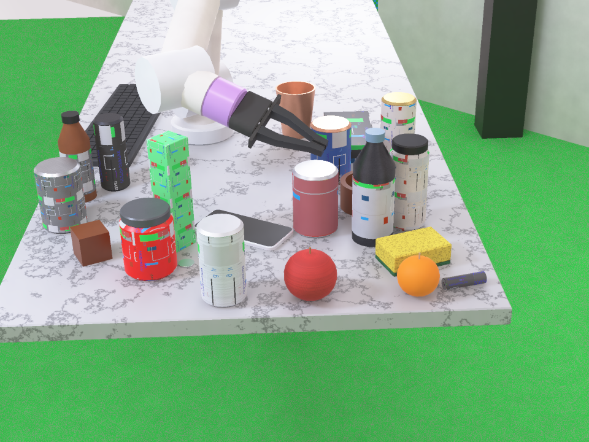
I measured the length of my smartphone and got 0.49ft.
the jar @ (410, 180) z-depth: 4.7ft
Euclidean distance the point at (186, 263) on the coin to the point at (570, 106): 9.2ft
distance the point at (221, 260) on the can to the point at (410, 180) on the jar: 1.2ft
